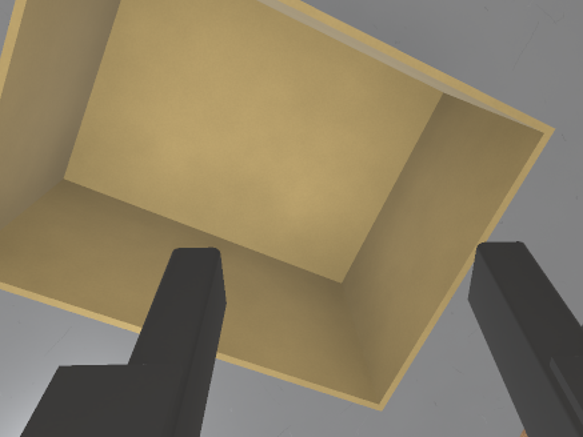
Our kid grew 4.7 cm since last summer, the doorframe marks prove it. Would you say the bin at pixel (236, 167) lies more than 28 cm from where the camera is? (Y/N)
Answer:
N.
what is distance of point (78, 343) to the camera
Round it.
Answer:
26 cm.
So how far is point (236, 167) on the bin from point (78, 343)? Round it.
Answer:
12 cm.
